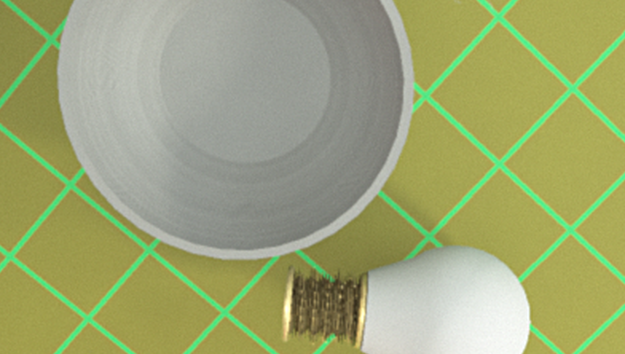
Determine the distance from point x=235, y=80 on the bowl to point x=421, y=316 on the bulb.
around 0.1m
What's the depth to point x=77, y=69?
around 0.31m
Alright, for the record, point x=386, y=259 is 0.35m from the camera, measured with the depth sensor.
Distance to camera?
0.35m
